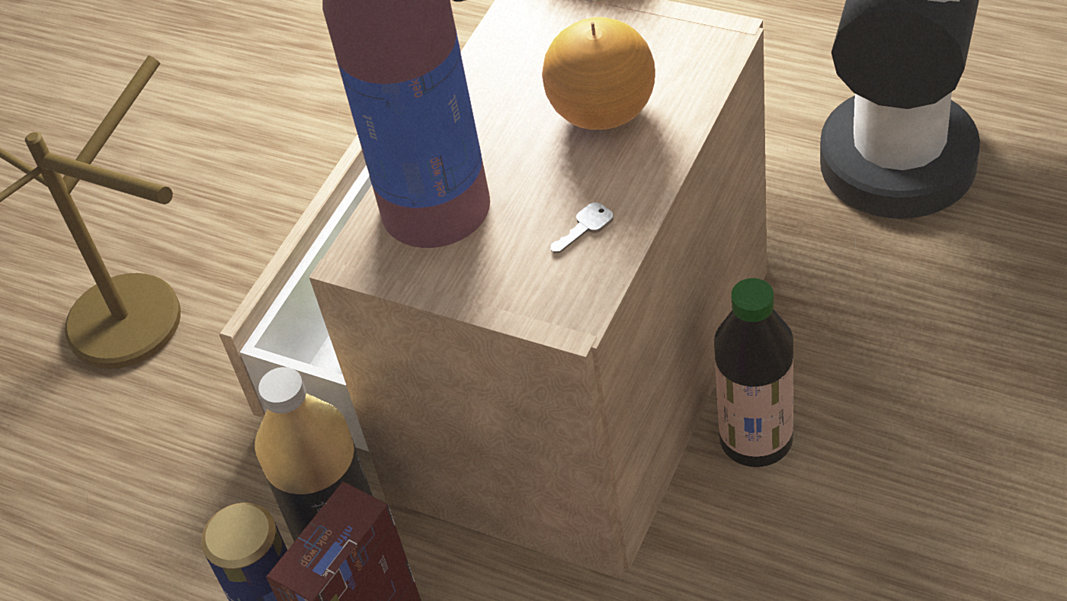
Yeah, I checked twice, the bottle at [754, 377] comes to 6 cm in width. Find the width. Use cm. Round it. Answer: 6
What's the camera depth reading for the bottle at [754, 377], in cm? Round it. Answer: 128
